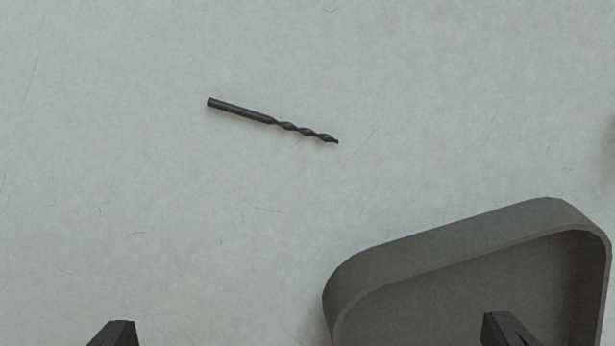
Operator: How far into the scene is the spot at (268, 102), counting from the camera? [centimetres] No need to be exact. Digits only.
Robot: 22
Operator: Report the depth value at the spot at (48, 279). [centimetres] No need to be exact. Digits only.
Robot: 24
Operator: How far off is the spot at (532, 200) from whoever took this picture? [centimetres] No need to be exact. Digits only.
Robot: 28
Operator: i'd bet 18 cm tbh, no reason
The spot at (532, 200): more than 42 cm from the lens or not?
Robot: No.
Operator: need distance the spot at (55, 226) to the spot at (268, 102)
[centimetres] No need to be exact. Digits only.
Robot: 11
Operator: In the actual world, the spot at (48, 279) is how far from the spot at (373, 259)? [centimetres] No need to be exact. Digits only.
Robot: 16
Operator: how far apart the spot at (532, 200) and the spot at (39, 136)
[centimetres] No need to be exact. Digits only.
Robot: 25
